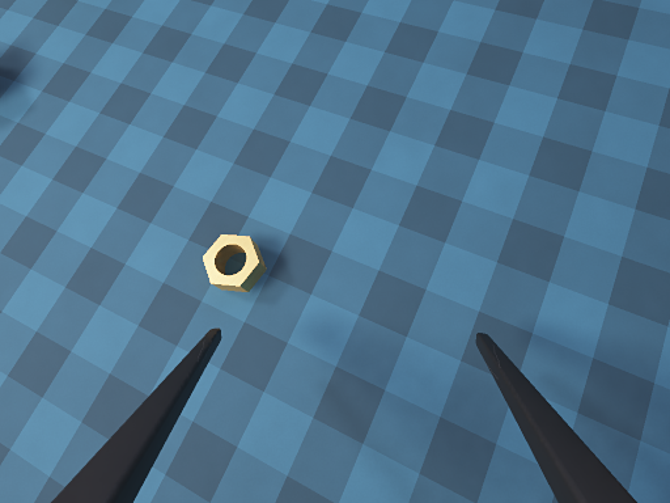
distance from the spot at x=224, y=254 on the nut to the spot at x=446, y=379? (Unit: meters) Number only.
0.124
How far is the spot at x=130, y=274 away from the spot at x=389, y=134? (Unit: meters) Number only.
0.162
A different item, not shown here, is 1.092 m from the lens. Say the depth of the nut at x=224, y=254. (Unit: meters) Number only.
0.208
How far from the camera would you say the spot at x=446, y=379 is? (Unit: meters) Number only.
0.182
